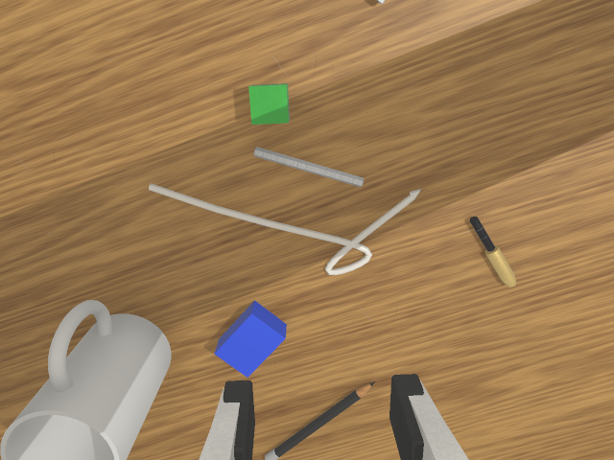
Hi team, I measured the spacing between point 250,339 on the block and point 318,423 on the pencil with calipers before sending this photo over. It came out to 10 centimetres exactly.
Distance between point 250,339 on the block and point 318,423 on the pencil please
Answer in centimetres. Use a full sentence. From point 250,339 on the block to point 318,423 on the pencil it is 10 centimetres.
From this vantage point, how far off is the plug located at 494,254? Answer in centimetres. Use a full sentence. Seen from the camera, the plug located at 494,254 lies at a depth of 34 centimetres.
